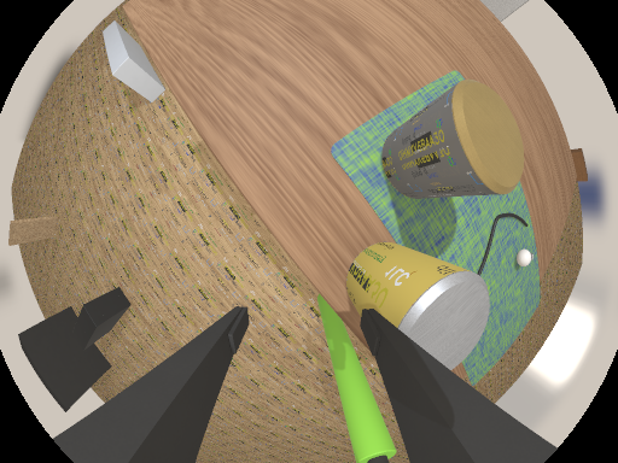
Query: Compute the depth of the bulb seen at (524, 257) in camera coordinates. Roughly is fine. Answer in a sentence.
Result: It's about 19 centimetres away.
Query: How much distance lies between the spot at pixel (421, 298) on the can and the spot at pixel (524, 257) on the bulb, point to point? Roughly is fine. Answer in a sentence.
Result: That's roughly 29 centimetres.
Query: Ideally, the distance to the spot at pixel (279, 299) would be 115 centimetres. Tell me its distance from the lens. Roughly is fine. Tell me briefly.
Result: Maybe 114 centimetres.
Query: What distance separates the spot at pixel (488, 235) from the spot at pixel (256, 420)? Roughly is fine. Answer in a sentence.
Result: It comes to 213 centimetres.
